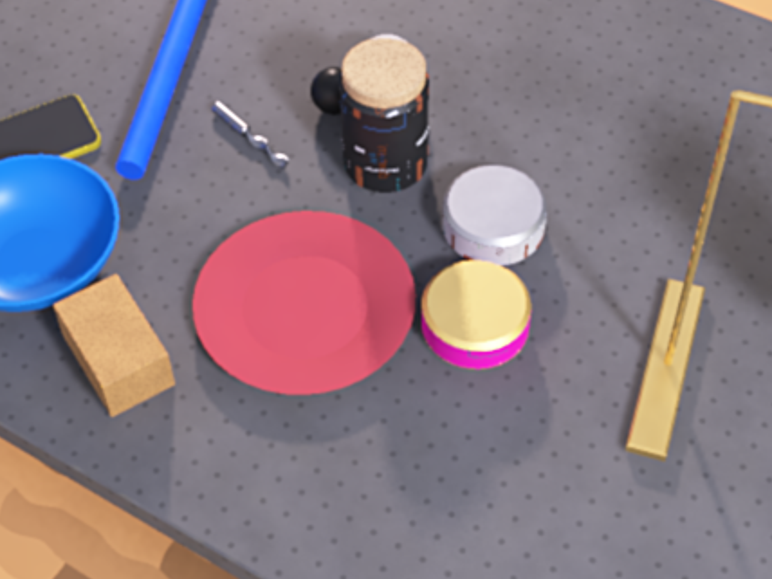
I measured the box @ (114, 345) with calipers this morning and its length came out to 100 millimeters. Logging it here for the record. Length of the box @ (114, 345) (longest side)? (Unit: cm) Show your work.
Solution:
Physical size = 10.0 cm (as stated)
Answer: 10.0 cm
